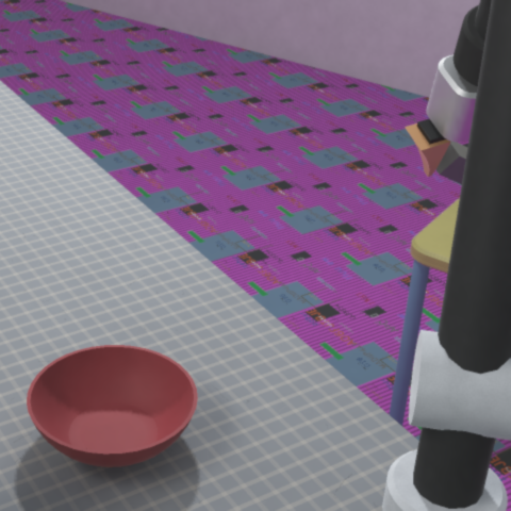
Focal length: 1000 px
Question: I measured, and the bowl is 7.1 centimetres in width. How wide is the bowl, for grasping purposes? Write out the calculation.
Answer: Physical size ≈ 7.1 cm (your figure)
So the width is 7.1 cm.
